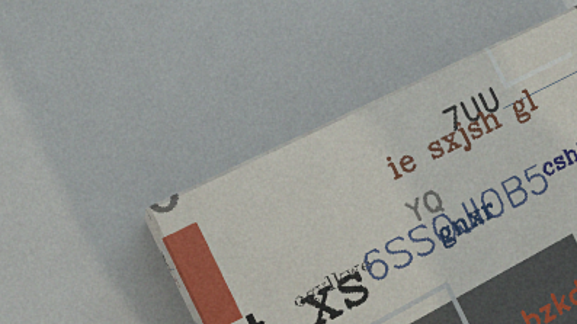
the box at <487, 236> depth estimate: 6.7 in.
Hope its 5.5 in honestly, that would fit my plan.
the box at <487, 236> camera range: 6.7 in.
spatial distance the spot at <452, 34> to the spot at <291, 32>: 1.9 in.
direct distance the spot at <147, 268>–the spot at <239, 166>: 2.1 in.
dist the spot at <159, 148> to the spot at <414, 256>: 3 in.
